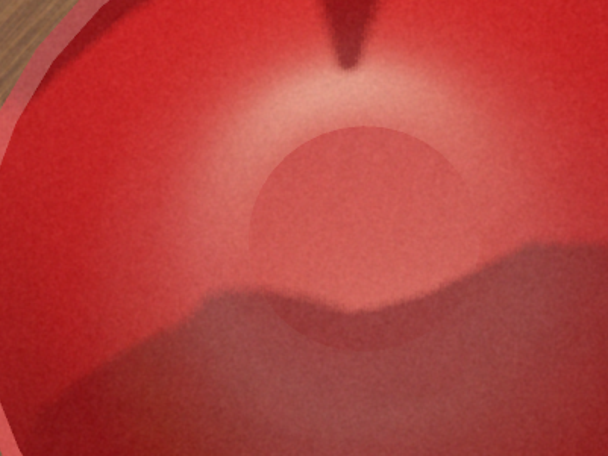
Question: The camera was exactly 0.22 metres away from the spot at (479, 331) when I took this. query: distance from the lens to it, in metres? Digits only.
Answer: 0.22

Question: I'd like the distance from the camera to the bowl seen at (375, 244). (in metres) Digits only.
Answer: 0.217

